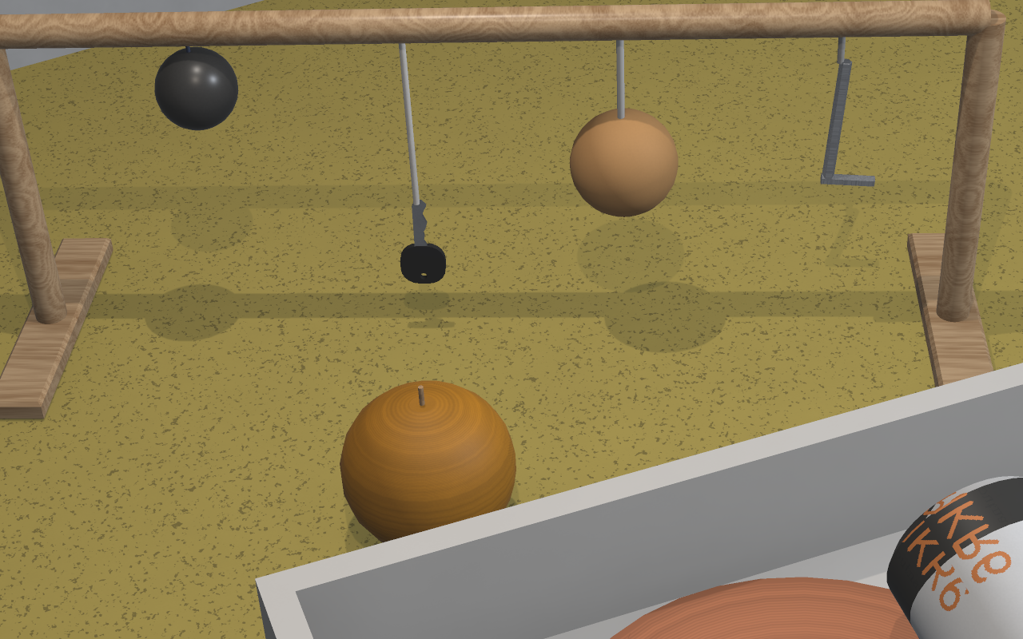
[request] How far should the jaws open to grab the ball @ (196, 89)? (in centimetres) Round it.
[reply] Approximately 4 centimetres.
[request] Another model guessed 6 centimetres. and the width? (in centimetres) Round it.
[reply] Approximately 4 centimetres.
